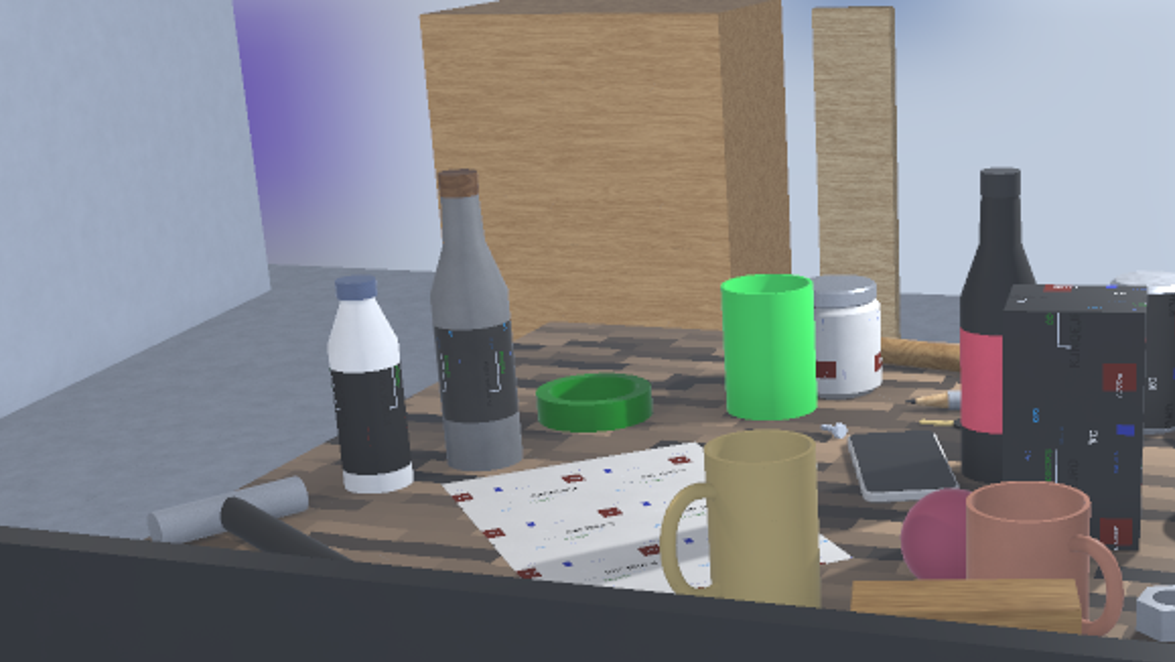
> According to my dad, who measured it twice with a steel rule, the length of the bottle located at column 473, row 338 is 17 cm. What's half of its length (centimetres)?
That comes to 8.5 cm.
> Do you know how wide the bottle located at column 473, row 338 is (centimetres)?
4.1 cm
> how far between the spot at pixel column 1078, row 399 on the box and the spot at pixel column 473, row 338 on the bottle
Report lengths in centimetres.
Straight line: 35.1 cm.
